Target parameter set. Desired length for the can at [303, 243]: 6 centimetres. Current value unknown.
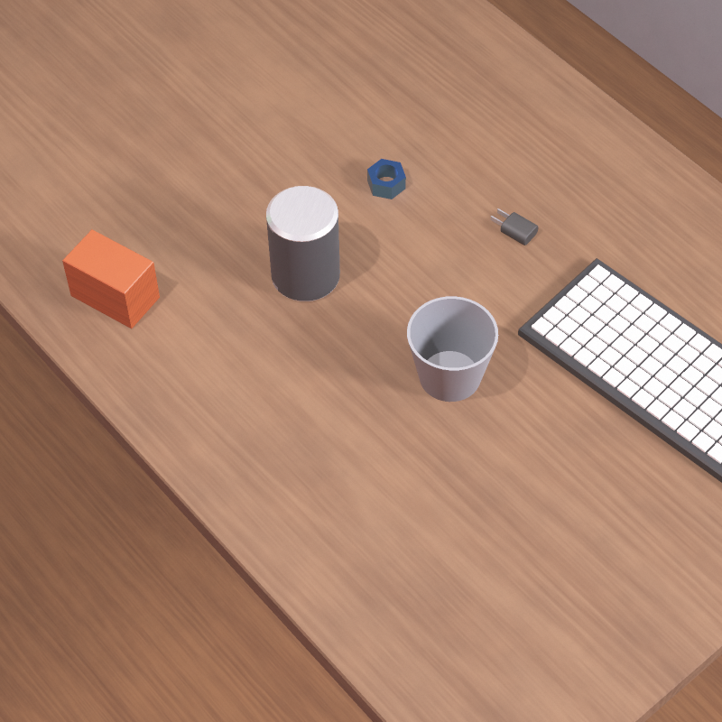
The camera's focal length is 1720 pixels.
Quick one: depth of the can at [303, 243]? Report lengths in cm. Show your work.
Actual span ≈ 12.4 cm
Edges: (301, 186), (305, 300)
Span in the image = sqrt((305 - 301)^2 + (300 - 186)^2) = 114 px
Distance from the camera = focal length * actual span / span in the image = 1720 * 12.4 / 114 = 187.1 cm
